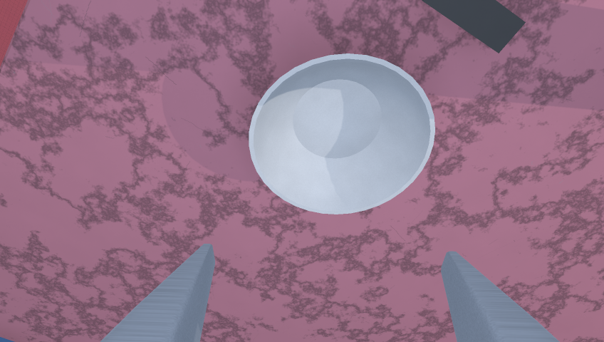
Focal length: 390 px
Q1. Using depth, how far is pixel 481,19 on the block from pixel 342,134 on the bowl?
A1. ~4.5 inches

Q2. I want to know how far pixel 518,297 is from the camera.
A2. ~16 inches

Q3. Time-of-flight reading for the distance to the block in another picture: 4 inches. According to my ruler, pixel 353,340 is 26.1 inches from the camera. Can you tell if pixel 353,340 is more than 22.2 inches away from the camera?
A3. yes

